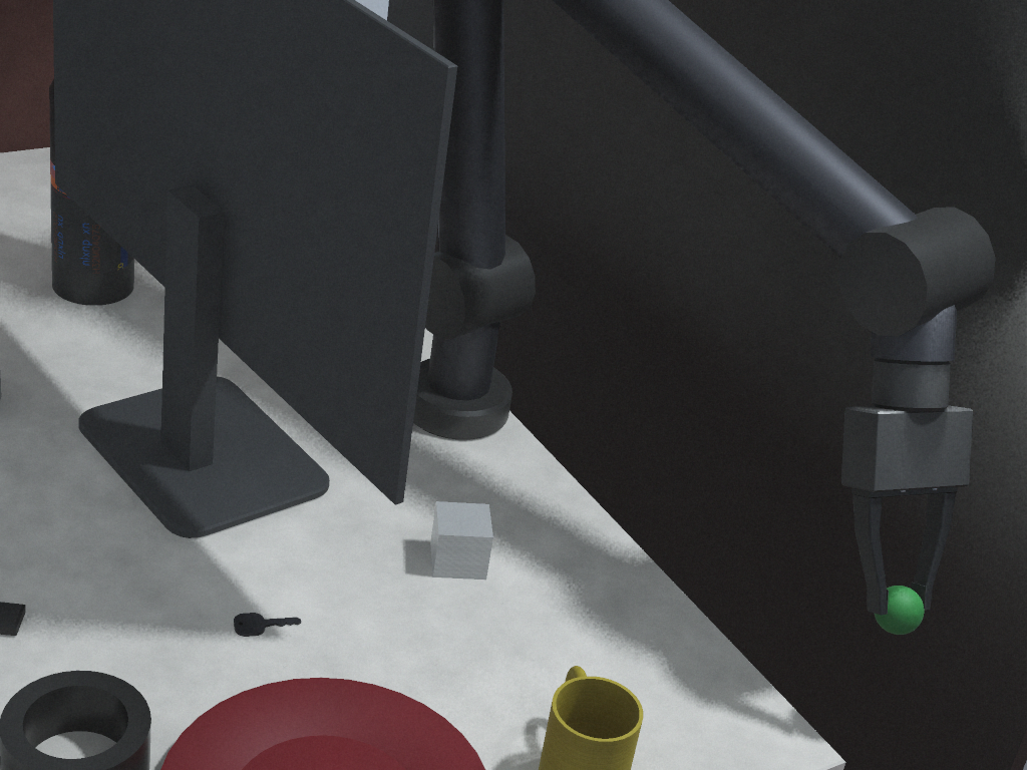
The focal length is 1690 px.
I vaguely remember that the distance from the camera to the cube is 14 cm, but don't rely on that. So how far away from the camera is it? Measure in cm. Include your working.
Real size ≈ 5.4 cm
Opposite edges: (431, 539), (491, 542)
Size in pixels = √((491 − 431)² + (542 − 539)²) = 60 px
Distance from the camera = focal length × real size / size in pixels = 1690 × 5.4 / 60 = 152.1 cm
